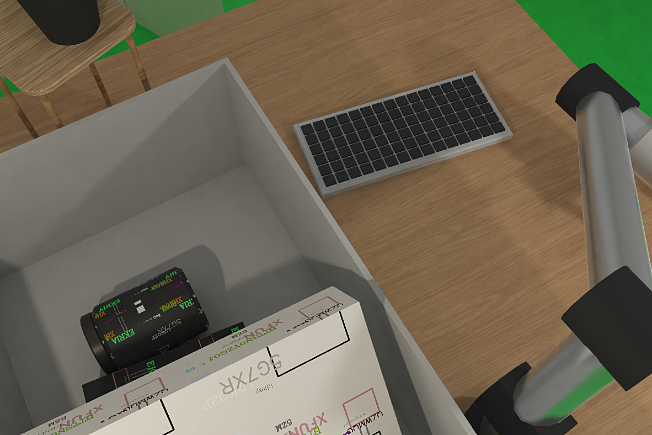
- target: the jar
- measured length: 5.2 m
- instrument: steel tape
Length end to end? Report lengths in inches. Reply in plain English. 5.2 m can't be right. It looks like about 5.2 in.
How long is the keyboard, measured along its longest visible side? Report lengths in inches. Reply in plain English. My estimate is 11.8 in.
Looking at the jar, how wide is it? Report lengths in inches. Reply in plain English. Probably around 3.3 in.
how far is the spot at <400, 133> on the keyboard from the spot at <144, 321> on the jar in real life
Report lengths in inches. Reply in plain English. Somewhere around 17.9 in.
